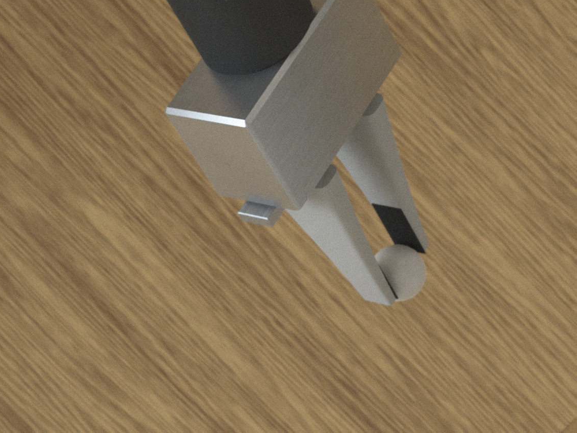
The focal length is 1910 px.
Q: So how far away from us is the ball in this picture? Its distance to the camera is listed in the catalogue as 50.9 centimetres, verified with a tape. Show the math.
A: Distance = 50.9 cm (as stated)
So the depth is 50.9 cm.
